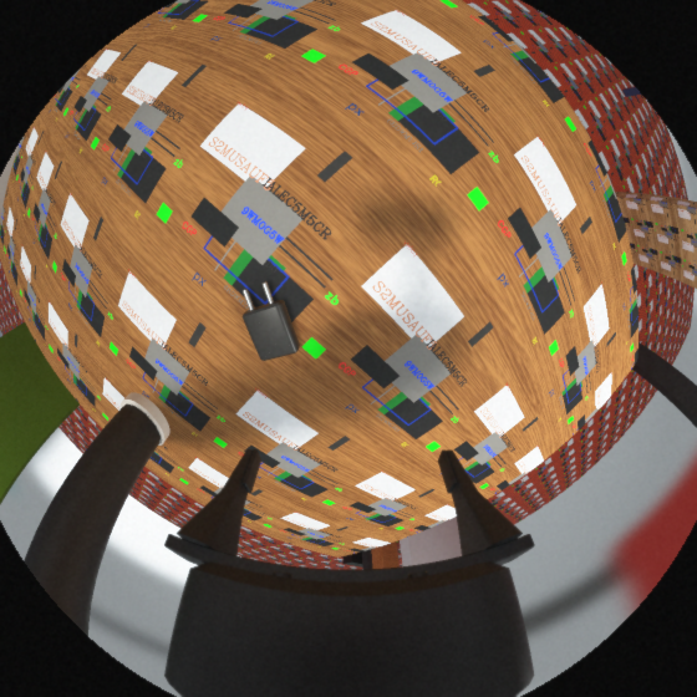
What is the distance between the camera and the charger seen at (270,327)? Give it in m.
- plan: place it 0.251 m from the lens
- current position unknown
about 0.193 m

